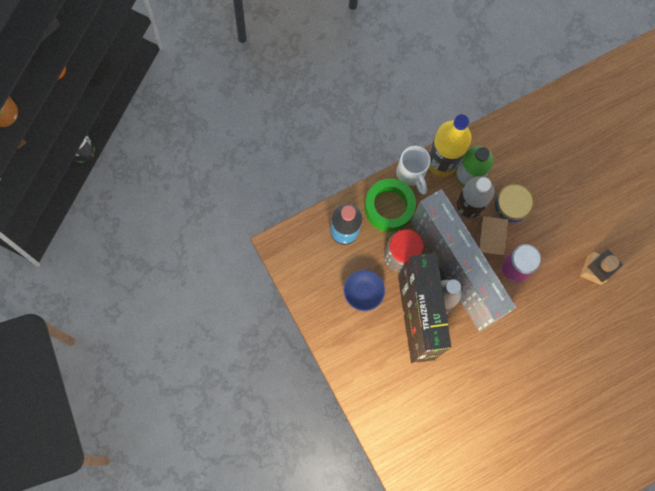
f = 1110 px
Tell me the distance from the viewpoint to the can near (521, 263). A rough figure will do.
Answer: Along the camera's viewing axis, the can near (521, 263) is 2.4m out.
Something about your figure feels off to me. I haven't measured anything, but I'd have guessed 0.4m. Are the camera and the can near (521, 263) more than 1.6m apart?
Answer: Yes.
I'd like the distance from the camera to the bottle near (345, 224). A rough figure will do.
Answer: The depth at the bottle near (345, 224) is 2.4m.
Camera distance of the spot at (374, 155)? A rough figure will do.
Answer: The z-distance from the camera to the spot at (374, 155) is 3.5m.
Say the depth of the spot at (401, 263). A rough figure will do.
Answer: The z-distance from the camera to the spot at (401, 263) is 2.4m.
